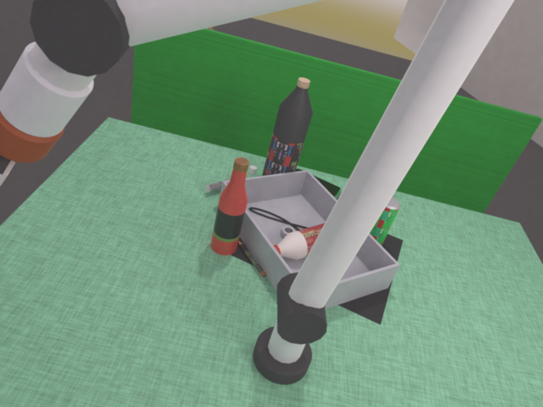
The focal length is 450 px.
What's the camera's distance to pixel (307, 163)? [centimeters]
Estimated at 166 cm.

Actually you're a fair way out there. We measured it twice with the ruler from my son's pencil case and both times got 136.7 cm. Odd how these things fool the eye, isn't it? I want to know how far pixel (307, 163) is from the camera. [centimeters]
That's given as 136.7 cm.

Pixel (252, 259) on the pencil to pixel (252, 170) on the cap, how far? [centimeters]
I get 29.7 cm.

